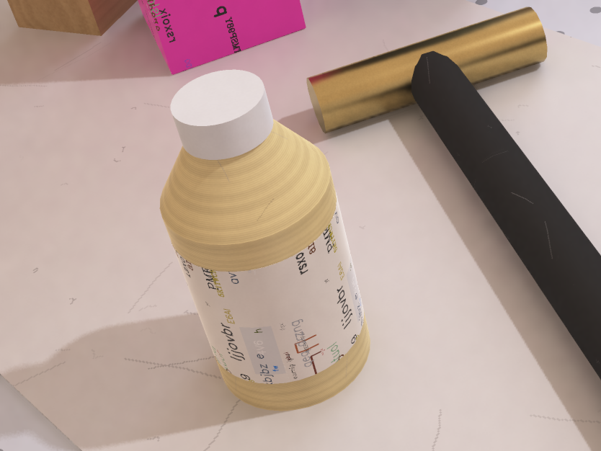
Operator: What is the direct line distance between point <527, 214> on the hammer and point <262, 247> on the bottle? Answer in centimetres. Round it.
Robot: 12 centimetres
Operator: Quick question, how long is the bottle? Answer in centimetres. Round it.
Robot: 12 centimetres
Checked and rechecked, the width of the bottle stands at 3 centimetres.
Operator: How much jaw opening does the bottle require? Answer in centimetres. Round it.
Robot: 3 centimetres
